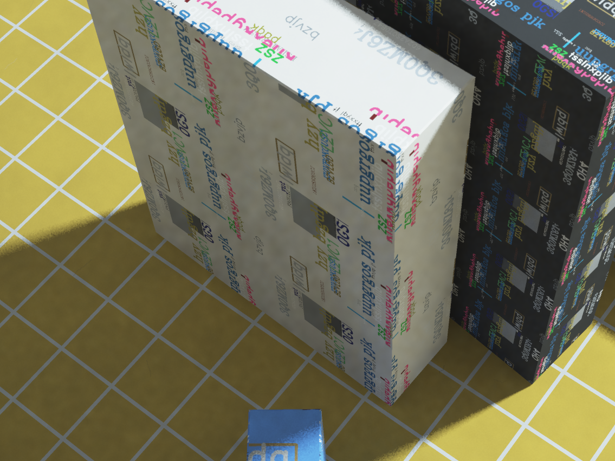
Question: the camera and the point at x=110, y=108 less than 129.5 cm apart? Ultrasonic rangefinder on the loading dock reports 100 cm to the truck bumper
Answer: yes

